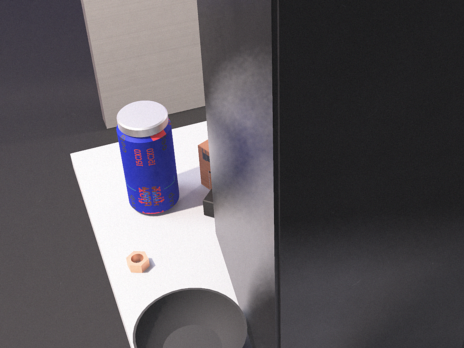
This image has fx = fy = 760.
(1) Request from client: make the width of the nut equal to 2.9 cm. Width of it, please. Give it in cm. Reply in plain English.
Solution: The span of the nut from edge to edge is 2.8 cm.
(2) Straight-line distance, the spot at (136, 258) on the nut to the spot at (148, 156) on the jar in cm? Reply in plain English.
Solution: The straight-line distance between the spot at (136, 258) on the nut and the spot at (148, 156) on the jar is 13.3 cm.
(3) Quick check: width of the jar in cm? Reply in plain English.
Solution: The width across the jar works out to 6.9 cm.
